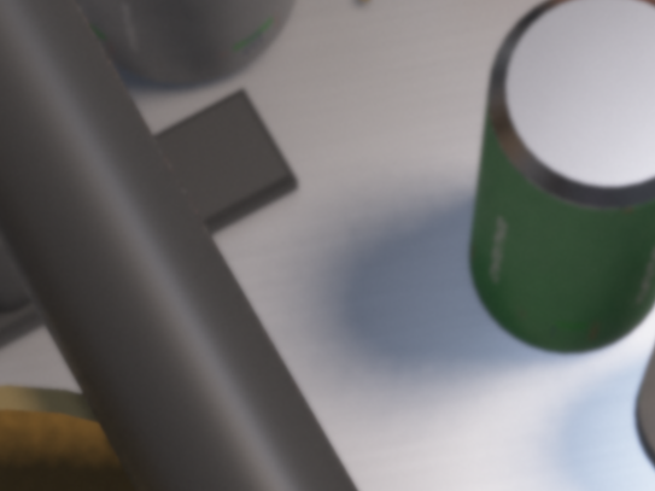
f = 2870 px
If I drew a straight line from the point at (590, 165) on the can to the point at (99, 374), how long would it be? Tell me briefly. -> Roughly 31.6 cm in a straight line.
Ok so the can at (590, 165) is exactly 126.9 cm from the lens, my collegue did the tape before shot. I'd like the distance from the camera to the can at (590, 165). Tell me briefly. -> No need to estimate: it's 126.9 cm.
